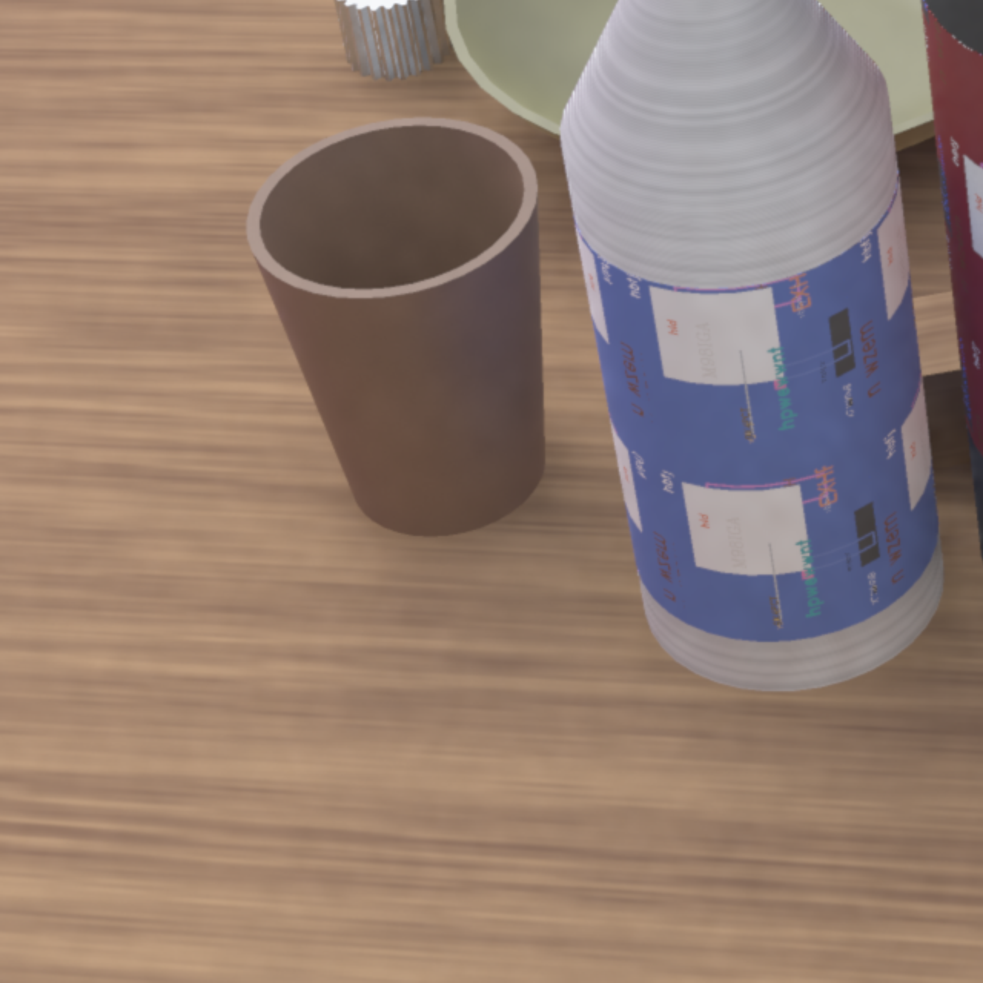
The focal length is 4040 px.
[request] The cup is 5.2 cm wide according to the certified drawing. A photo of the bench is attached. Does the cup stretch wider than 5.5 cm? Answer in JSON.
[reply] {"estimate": false}
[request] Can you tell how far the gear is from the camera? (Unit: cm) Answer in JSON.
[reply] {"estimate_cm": 95.8}
